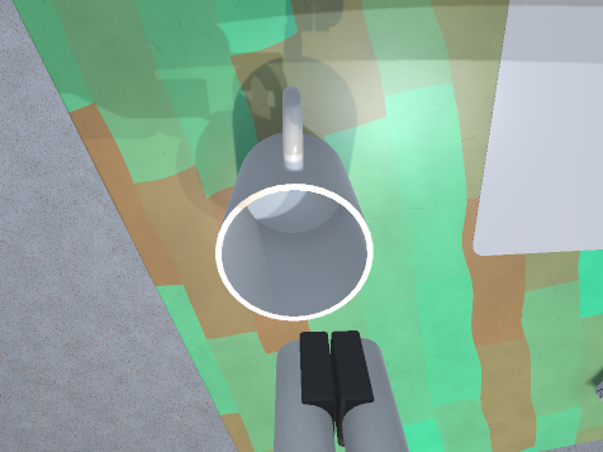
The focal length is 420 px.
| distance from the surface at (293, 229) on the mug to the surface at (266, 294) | 85 mm |
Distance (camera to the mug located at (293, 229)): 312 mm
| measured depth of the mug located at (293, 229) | 312 mm |
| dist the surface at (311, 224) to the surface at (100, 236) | 880 mm |
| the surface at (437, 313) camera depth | 355 mm |
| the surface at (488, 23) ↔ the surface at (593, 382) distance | 348 mm |
